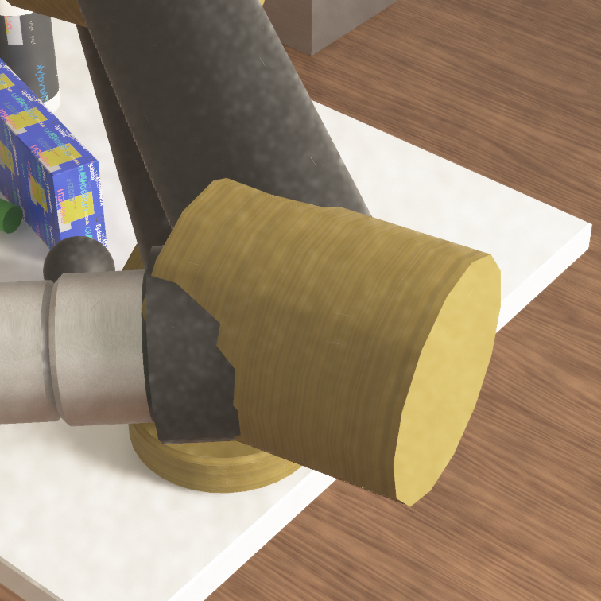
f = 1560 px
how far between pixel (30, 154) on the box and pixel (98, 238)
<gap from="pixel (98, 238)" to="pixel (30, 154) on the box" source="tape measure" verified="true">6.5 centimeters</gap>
6.5 centimeters

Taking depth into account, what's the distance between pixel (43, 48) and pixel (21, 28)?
around 2.4 centimeters

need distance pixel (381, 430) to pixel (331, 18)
around 180.4 centimeters

